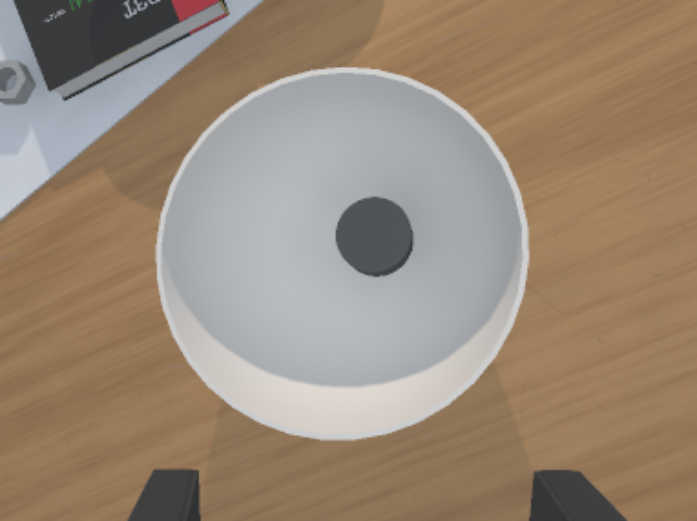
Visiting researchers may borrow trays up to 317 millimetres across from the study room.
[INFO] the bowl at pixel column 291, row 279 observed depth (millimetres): 485
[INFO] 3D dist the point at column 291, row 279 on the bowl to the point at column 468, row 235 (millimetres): 111
